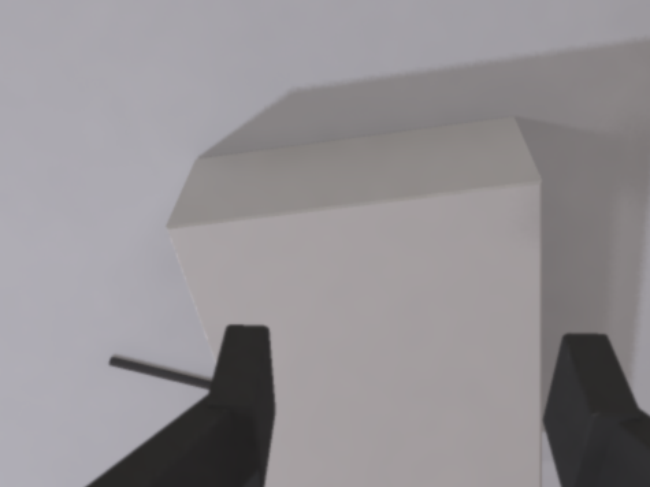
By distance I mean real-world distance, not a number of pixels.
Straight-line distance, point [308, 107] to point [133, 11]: 7 centimetres.
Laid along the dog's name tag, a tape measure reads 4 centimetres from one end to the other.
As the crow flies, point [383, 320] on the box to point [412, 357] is 2 centimetres.
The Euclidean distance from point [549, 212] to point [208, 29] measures 15 centimetres.
